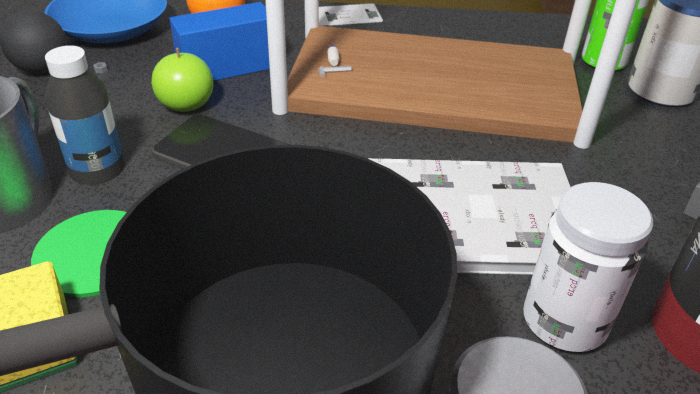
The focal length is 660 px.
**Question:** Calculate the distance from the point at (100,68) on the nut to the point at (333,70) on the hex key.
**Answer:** ~261 millimeters.

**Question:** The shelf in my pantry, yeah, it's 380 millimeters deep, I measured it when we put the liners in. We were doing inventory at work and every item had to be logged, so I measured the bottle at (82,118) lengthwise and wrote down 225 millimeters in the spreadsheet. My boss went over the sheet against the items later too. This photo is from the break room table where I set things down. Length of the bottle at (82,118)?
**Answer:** 225 millimeters.

